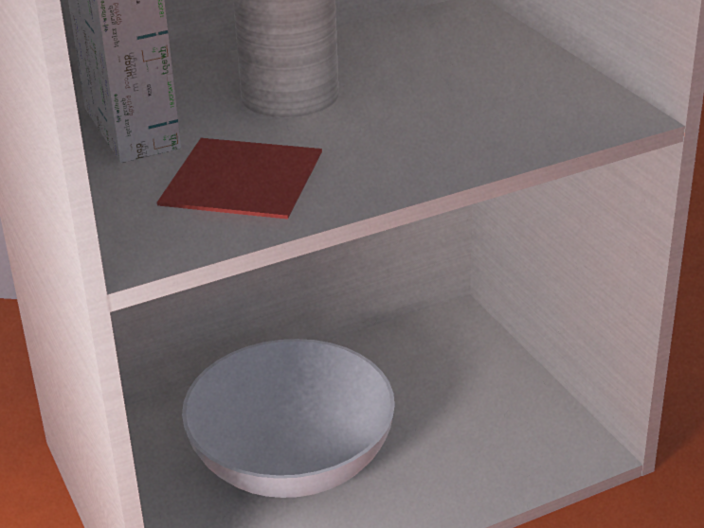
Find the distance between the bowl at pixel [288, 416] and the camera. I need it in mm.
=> roughly 1045 mm
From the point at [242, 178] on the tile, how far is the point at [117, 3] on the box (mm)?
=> roughly 128 mm
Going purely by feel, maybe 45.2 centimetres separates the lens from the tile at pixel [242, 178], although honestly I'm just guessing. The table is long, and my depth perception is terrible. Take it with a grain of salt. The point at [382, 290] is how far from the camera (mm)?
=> roughly 1135 mm
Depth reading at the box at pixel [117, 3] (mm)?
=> roughly 756 mm
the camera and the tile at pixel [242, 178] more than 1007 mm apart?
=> nope
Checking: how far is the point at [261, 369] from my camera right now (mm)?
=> roughly 1051 mm
